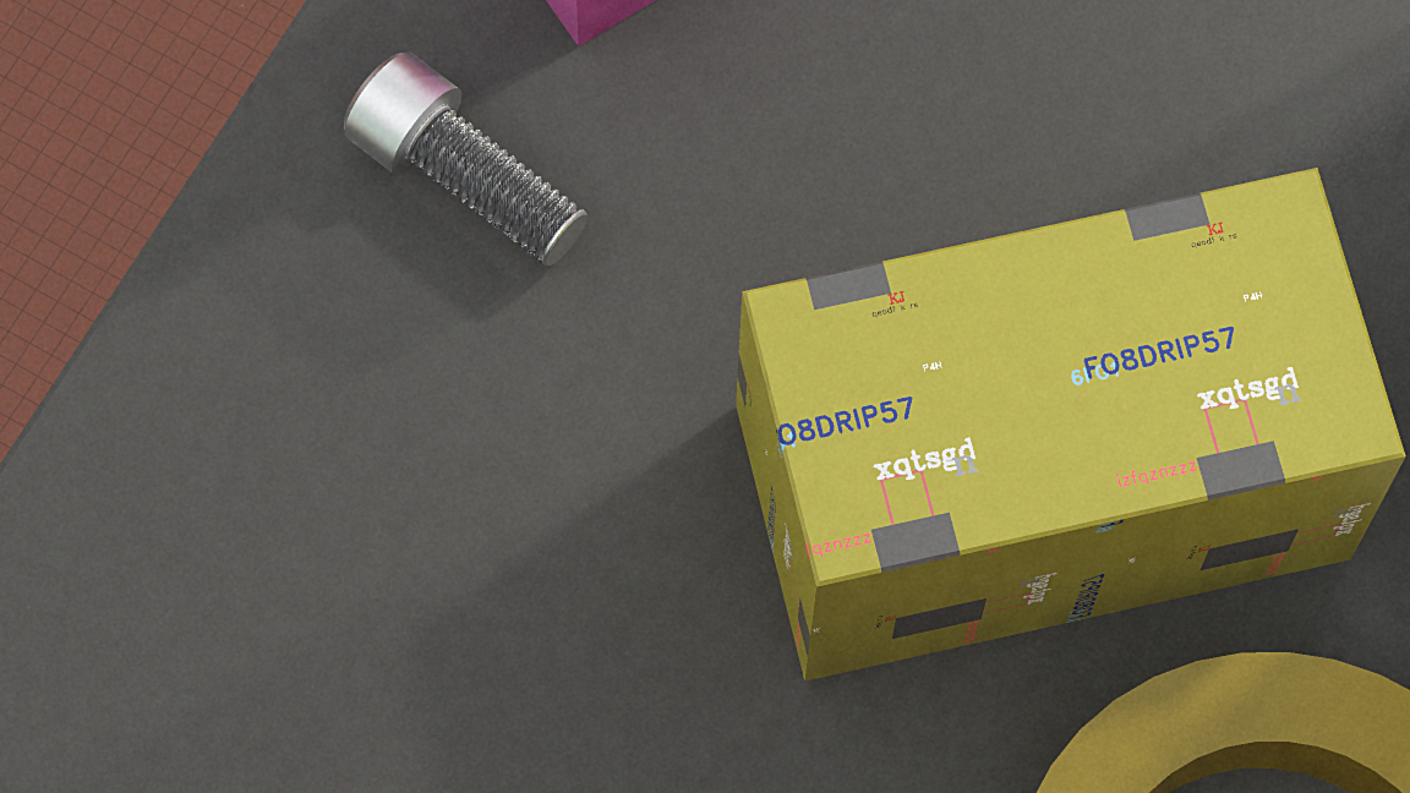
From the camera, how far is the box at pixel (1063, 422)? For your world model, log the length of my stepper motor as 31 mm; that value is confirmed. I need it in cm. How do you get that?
True size ≈ 13.8 cm
Edges: (758, 489), (1373, 353)
Apparent size = sqrt((1373 - 758)^2 + (489 - 353)^2) = 630 px
Focal length ≈ 4250 px
Depth = focal length * true size / apparent size = 4250 * 13.8 / 630 = 93.1 cm
